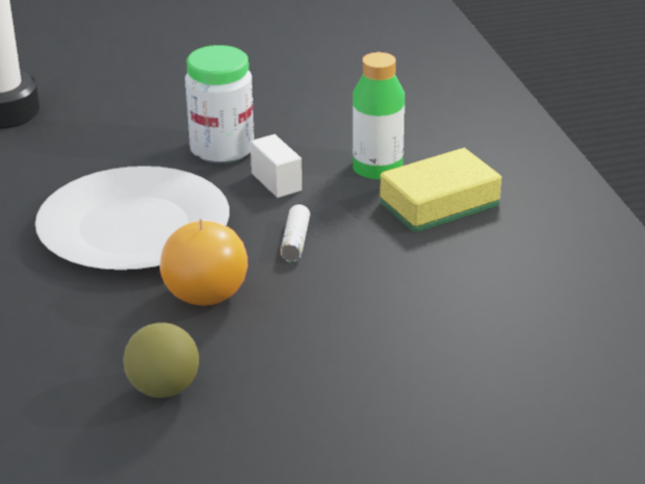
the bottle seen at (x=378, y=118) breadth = 1.8 inches
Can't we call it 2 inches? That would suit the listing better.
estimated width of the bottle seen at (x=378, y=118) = 1.8 inches
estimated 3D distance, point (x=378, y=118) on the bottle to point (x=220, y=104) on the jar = 5.9 inches
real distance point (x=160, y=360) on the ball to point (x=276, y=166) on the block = 12.3 inches
